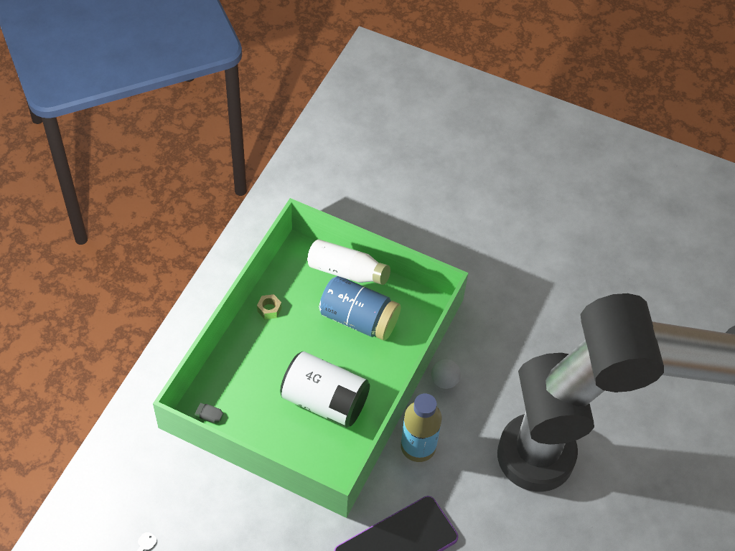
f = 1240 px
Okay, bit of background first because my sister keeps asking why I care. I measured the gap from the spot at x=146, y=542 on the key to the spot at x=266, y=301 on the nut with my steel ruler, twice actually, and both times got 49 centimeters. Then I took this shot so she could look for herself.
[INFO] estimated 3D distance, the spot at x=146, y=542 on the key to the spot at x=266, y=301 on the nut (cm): 49
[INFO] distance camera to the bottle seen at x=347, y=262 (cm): 219
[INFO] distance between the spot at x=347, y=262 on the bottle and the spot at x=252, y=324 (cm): 21
